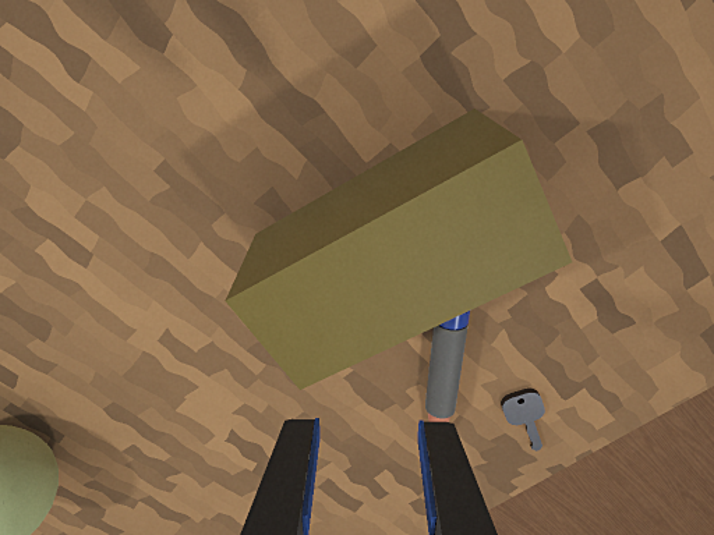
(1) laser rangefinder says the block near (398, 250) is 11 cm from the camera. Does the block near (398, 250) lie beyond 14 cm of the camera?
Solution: no
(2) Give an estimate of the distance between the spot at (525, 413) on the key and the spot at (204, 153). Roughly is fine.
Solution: 16 cm
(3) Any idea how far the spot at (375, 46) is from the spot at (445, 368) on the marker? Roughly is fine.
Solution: 11 cm
